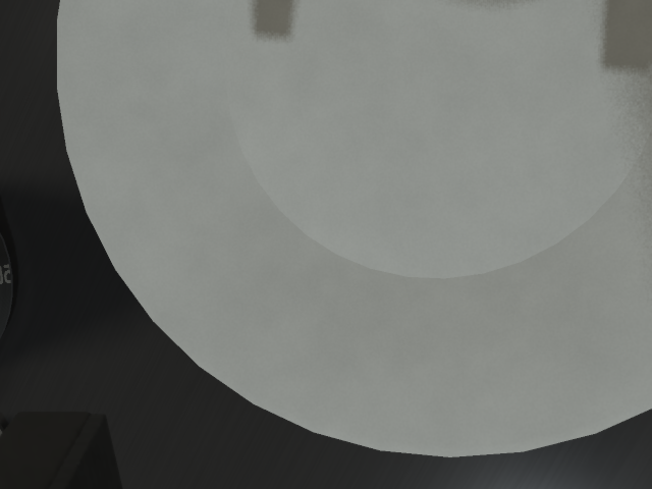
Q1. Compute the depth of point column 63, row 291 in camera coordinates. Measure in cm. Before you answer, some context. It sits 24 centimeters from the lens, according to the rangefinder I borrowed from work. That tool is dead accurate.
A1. 24 centimeters

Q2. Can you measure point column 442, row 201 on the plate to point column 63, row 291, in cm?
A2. 13.7 centimeters

